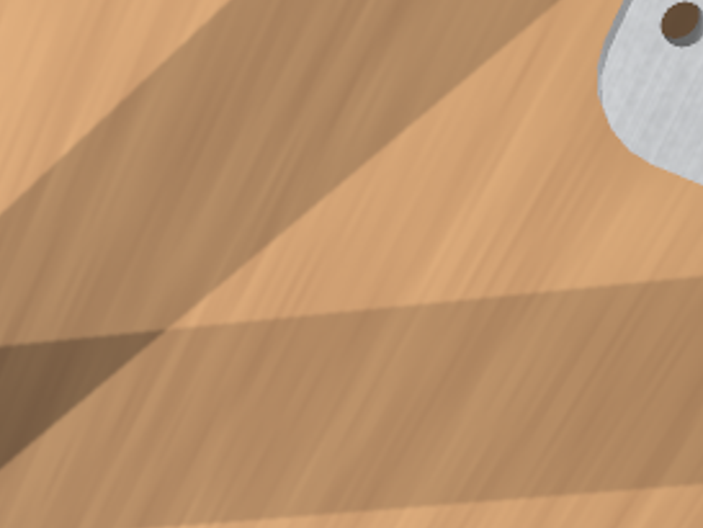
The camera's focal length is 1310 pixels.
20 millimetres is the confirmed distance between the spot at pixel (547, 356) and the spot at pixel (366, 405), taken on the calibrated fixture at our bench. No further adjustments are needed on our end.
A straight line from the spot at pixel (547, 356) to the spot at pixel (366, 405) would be 20 millimetres long.
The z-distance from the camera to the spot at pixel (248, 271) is 137 millimetres.
